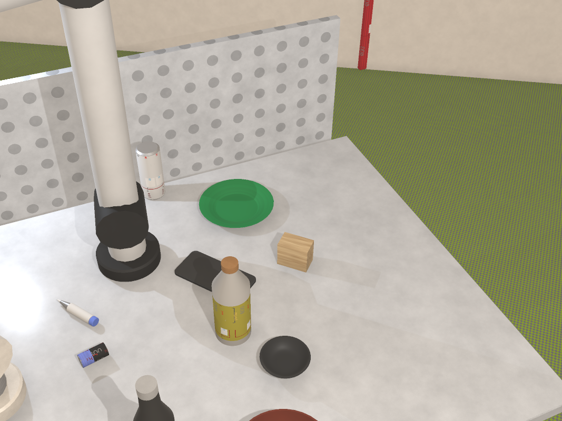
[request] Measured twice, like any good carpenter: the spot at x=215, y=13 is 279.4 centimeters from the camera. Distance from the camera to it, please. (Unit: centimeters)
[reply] 279.4 cm.
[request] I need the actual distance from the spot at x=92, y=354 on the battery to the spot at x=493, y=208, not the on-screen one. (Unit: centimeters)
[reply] About 161.6 cm.
